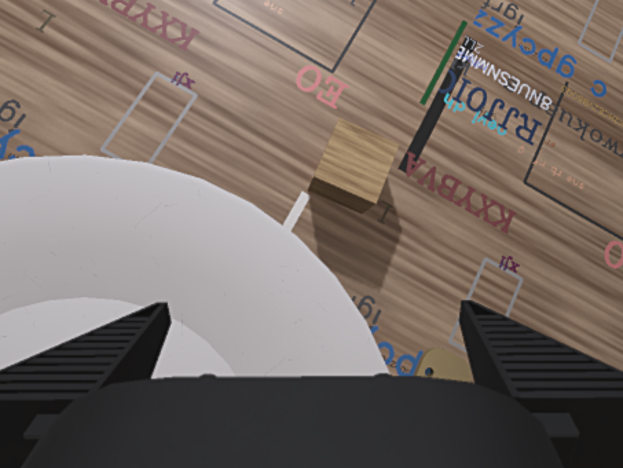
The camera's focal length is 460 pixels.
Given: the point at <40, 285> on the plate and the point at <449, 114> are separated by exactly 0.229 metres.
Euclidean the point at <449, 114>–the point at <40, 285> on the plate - 0.229 metres
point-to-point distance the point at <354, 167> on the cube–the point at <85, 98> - 0.145 metres
